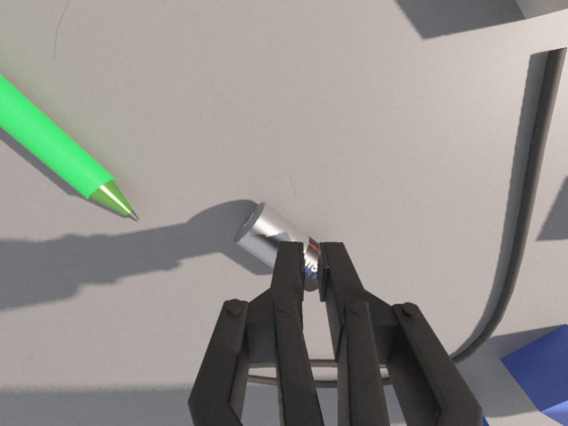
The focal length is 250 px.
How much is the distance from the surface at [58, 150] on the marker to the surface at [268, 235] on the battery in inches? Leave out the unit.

4

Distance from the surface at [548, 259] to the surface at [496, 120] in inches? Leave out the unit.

4

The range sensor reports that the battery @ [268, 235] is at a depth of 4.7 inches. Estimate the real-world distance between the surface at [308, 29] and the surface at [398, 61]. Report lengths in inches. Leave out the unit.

1.6

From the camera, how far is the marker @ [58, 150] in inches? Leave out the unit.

4.4

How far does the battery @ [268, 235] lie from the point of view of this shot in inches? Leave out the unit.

4.7

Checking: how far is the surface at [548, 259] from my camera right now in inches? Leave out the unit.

6.1

